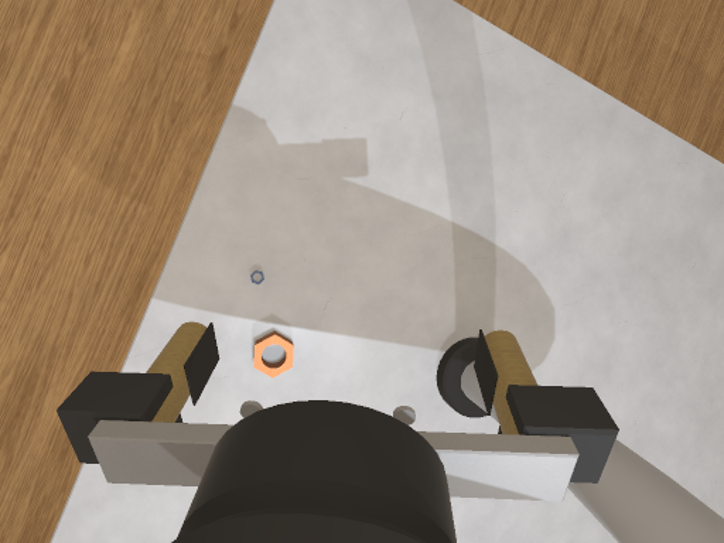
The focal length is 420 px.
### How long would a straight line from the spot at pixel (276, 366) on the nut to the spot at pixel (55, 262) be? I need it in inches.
My estimate is 34.5 in.

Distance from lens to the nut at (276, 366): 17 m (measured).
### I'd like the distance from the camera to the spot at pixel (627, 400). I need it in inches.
Somewhere near 21.7 in.

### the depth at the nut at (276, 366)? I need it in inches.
17 m can't be right. It looks like about 16.9 in.

